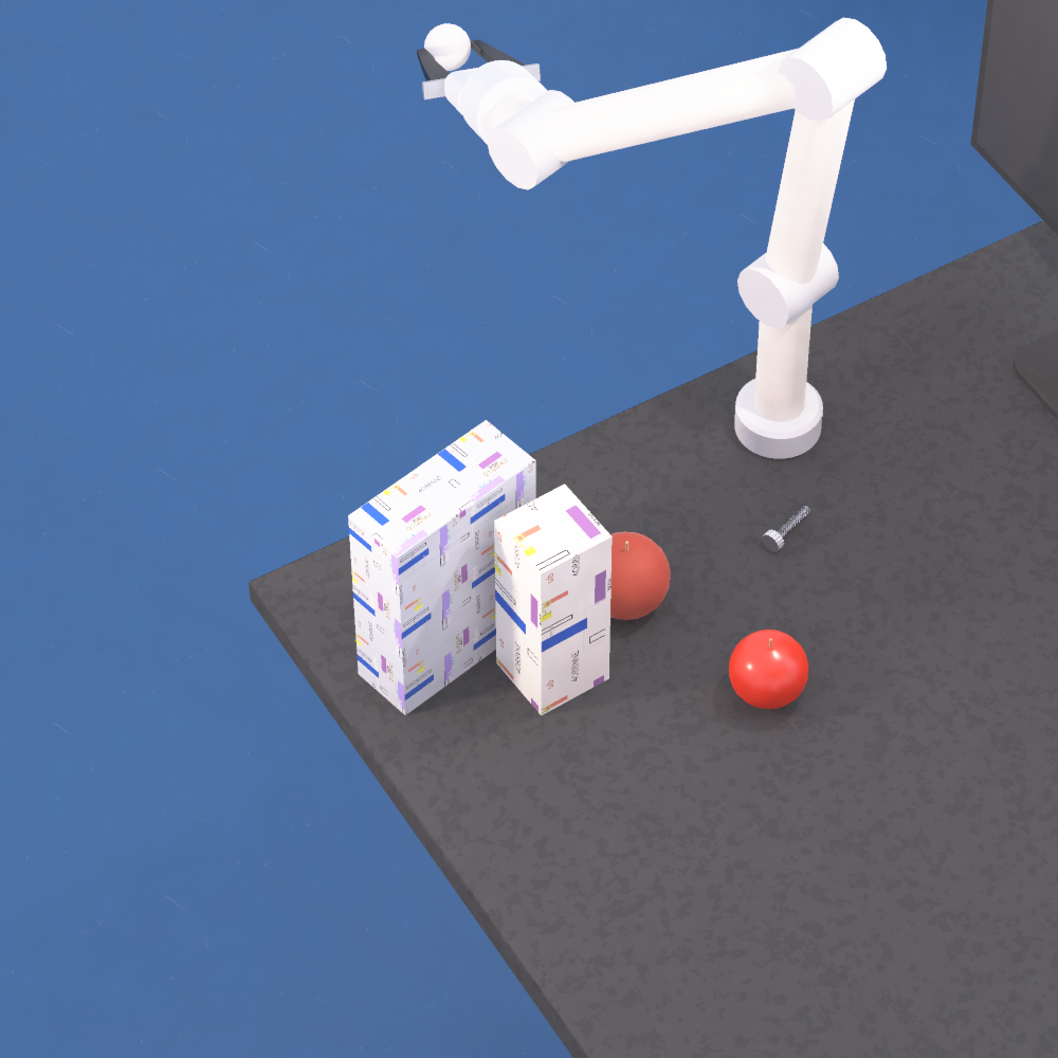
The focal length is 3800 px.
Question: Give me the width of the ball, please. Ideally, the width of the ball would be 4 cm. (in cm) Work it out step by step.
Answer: Depth: about 347.0 cm
Endpoints: (433, 29), (465, 61)
Apparent span = sqrt((465 - 433)^2 + (61 - 29)^2) = 45 px
Actual span = depth * apparent span / focal length = 347.0 * 45 / 3800 = 4.1 cm
